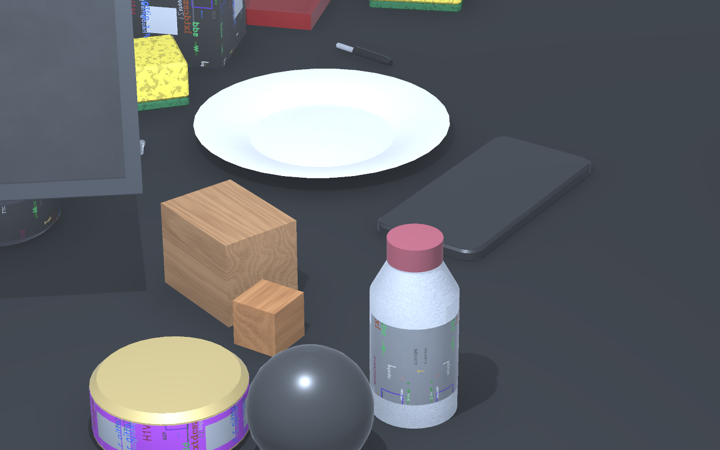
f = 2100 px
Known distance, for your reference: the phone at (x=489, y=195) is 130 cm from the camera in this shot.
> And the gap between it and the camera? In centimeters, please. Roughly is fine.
130 cm
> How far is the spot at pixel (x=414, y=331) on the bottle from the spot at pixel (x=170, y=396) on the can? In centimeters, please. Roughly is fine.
approximately 13 cm
